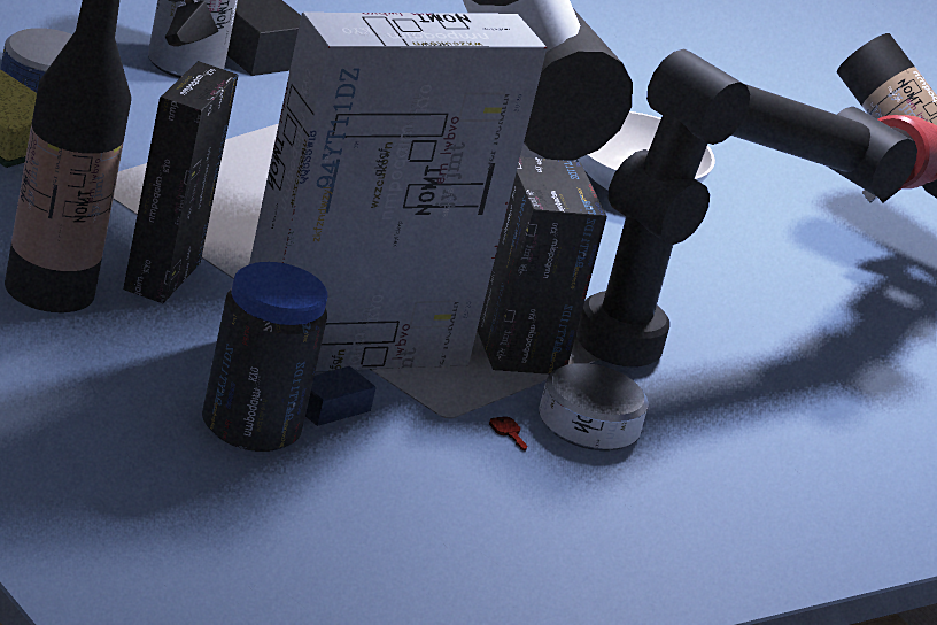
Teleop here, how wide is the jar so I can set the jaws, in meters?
0.08
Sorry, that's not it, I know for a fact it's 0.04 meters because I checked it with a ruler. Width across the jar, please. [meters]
0.04
